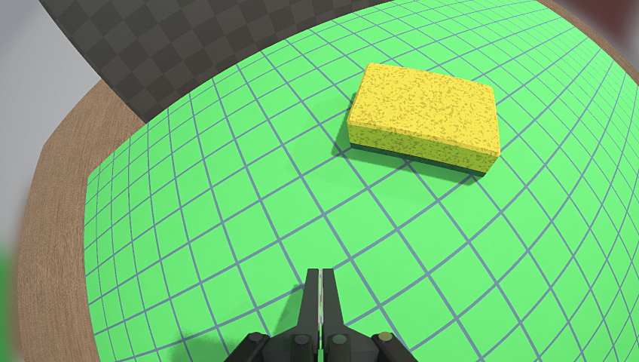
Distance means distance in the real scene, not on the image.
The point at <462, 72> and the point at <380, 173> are 0.145 meters apart.
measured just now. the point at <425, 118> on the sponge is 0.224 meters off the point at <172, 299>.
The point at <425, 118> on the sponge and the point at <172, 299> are 0.224 meters apart.
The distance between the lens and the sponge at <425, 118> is 0.145 meters.
